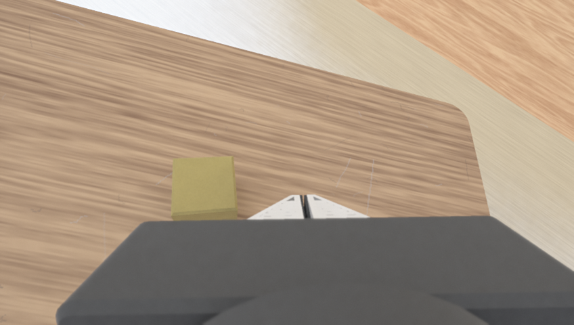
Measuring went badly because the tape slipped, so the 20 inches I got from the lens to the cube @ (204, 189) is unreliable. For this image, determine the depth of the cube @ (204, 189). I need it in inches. 5
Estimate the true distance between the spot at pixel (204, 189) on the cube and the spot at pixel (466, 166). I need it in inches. 7.1
